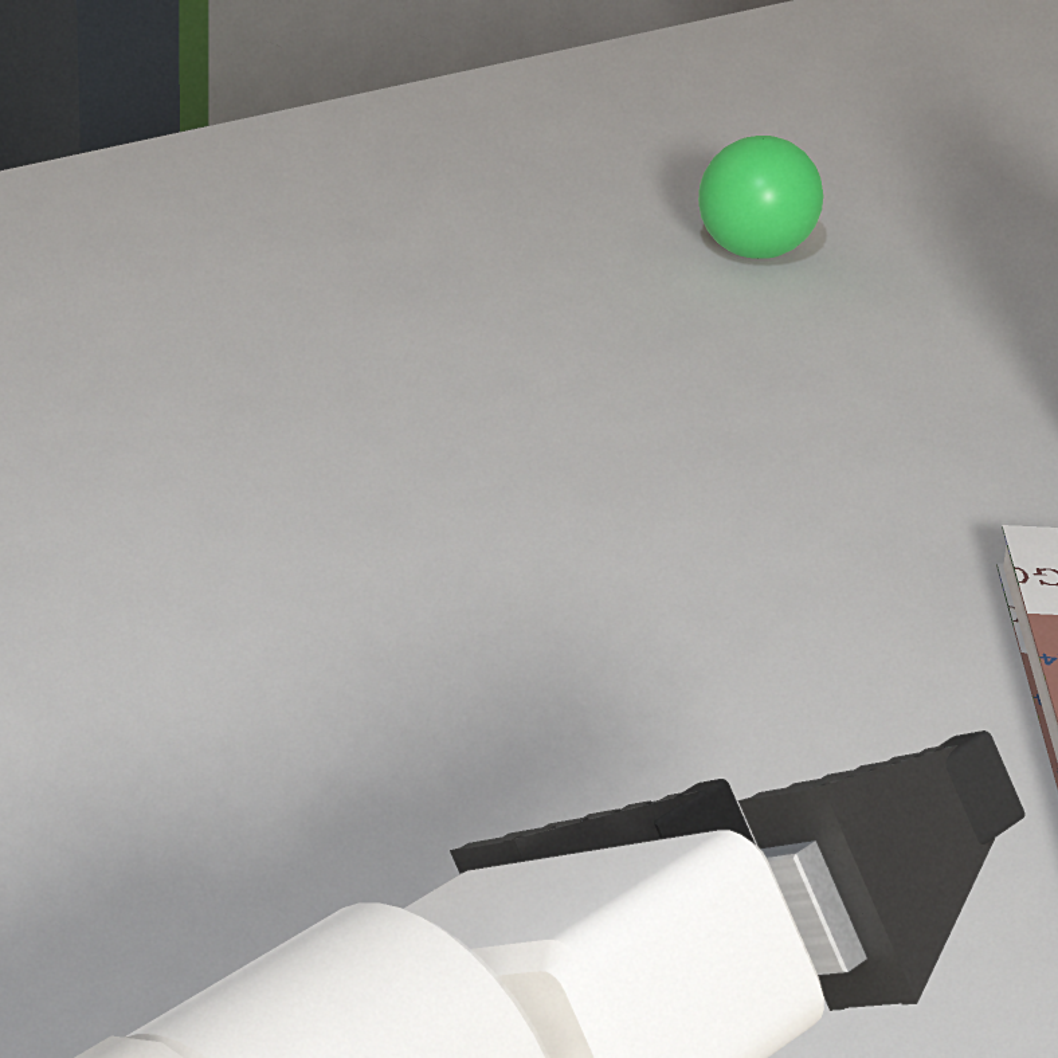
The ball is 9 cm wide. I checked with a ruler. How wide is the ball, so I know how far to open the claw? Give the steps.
Actual size ≈ 9.0 cm (as stated)
There's nothing to calculate: the width is 9.0 cm.
